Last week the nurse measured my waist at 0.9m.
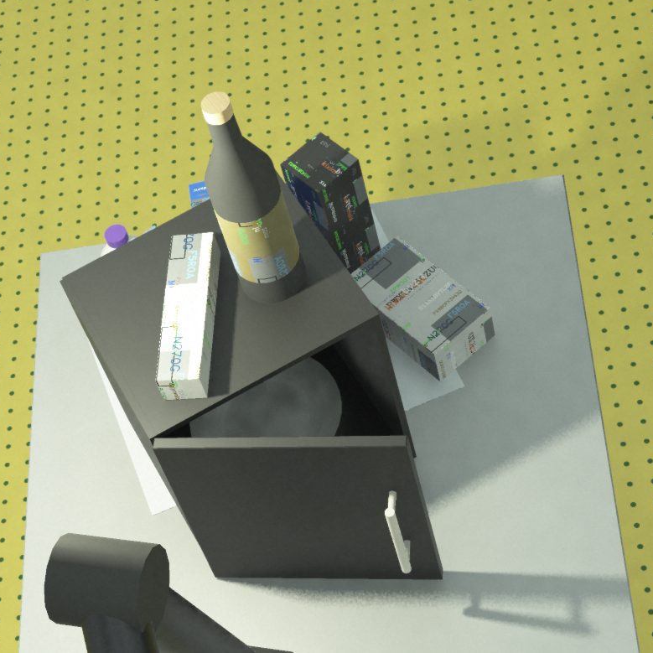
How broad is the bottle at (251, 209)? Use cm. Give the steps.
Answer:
Depth ≈ 194.1 cm
Endpoints: (213, 207), (279, 185)
Apparent span = √((279 − 213)² + (207 − 185)²) = 70 px
Focal length ≈ 1820 px
Physical span = depth × apparent span / focal length = 194.1 × 70 / 1820 = 7.5 cm
